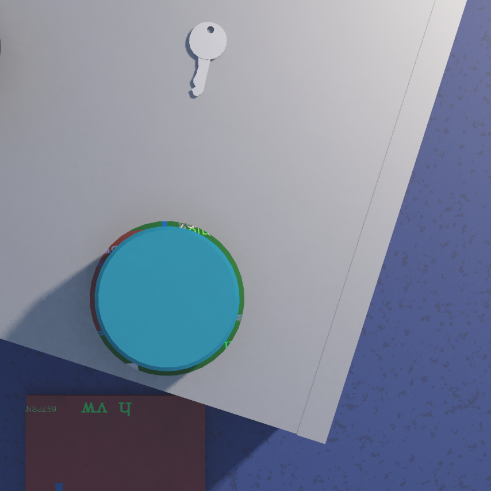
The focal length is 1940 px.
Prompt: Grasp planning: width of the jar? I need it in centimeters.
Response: Approximately 8 cm.

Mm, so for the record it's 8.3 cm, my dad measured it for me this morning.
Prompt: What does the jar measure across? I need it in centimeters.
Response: 8.3 cm

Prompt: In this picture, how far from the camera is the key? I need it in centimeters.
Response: 112.3 cm.

